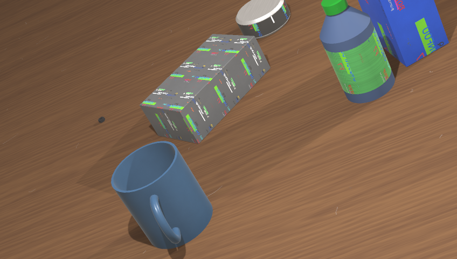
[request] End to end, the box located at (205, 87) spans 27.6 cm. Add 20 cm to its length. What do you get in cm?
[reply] 47.6 cm
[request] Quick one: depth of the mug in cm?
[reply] 131.1 cm
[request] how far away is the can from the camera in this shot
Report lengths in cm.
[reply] 178.6 cm
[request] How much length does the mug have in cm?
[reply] 17.9 cm
